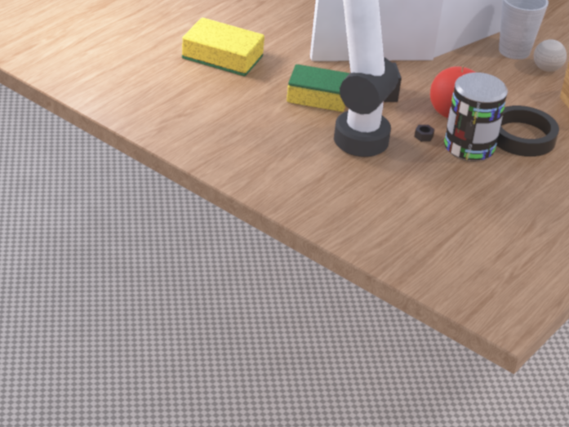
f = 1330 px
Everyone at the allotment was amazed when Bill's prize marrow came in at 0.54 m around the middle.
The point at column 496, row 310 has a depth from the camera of 1.69 m.
